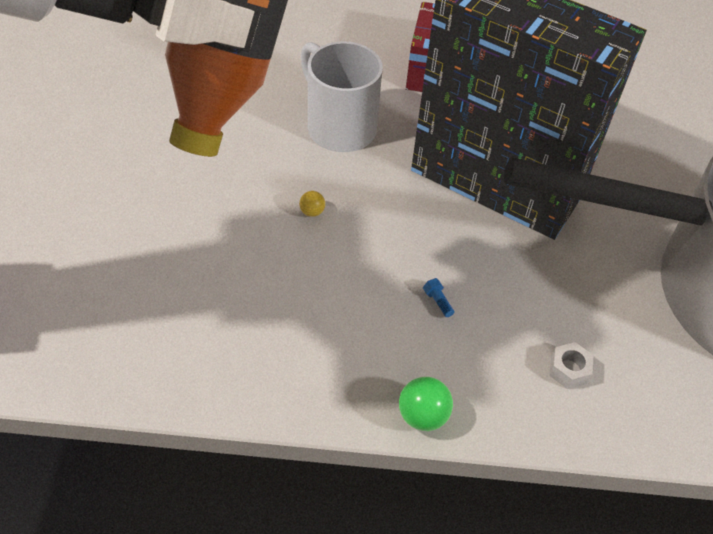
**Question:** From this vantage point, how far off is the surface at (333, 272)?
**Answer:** roughly 76.4 cm

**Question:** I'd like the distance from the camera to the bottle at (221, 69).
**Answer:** roughly 46.4 cm

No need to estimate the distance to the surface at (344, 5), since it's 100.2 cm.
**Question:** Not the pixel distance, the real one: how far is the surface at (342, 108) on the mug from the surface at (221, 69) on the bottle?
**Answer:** roughly 35.2 cm

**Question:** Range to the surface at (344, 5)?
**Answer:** 100.2 cm

